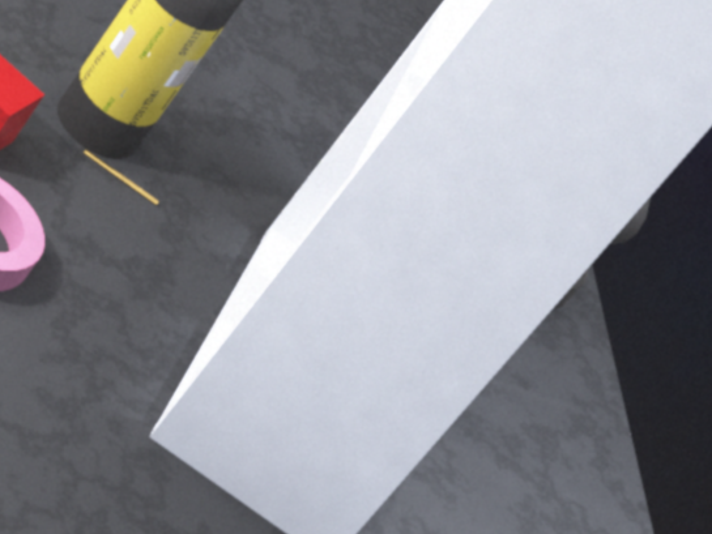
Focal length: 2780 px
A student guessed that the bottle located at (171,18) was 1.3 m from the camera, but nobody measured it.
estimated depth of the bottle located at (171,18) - 2.2 m.
